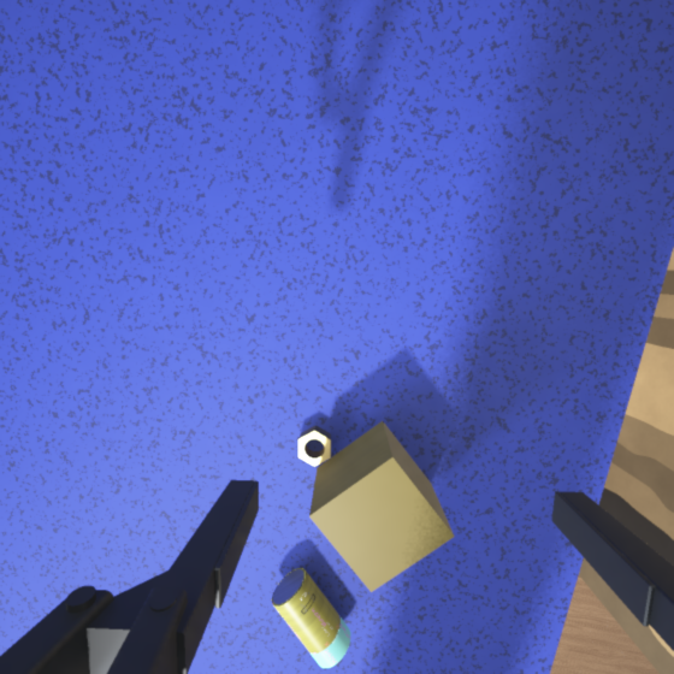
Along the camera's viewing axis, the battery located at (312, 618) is 22.3cm out.
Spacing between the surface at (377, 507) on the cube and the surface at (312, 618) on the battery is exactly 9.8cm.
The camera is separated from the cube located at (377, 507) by 18.4cm.
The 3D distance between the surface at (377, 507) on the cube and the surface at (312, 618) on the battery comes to 9.8cm.
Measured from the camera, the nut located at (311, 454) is 23cm away.
